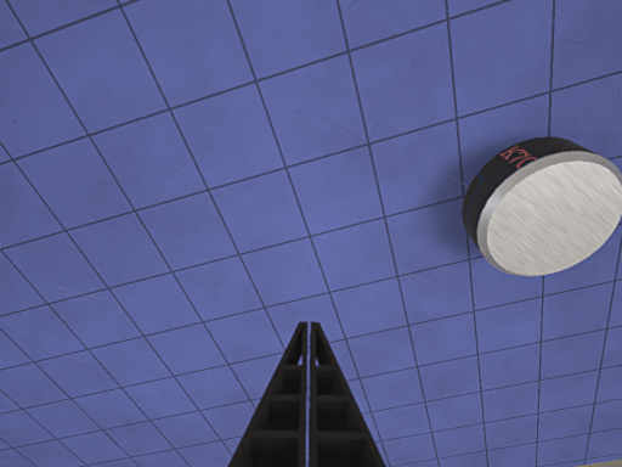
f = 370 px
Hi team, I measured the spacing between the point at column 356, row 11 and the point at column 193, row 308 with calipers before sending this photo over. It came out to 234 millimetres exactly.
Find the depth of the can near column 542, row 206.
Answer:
214 millimetres.
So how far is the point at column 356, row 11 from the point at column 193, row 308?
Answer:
According to the information above, 234 millimetres.
